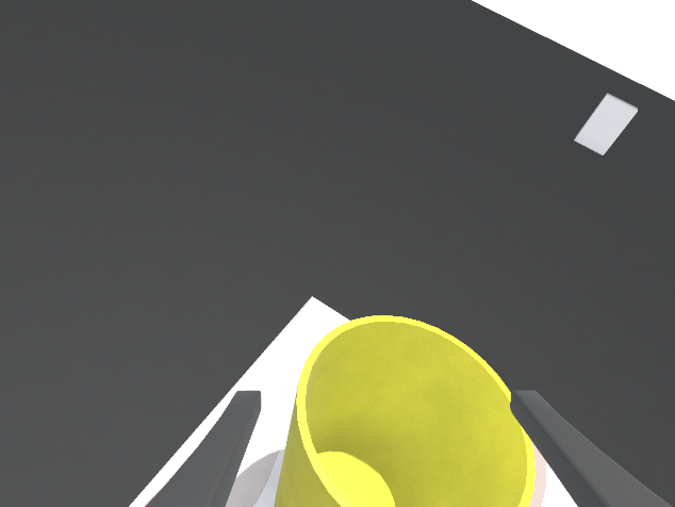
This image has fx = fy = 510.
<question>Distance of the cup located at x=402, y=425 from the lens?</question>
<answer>It's roughly 9.5 in from the lens.</answer>
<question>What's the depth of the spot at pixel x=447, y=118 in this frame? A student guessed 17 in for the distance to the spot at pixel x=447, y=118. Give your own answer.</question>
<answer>Roughly 89.4 in from the viewpoint.</answer>
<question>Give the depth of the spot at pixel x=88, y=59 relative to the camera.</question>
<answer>About 67.7 in from the camera.</answer>
